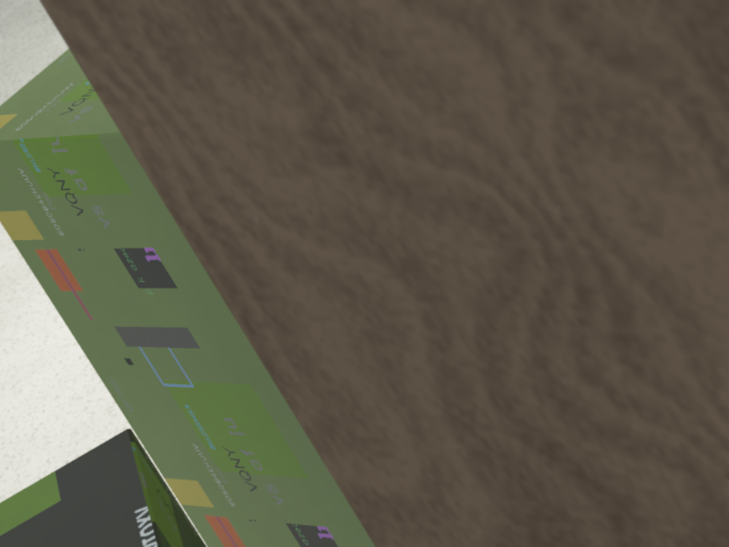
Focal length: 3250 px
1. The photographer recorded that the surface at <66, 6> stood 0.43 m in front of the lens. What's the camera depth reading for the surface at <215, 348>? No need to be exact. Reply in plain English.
0.67 m from the camera.
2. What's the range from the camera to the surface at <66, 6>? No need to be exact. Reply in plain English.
The depth is 0.43 m.
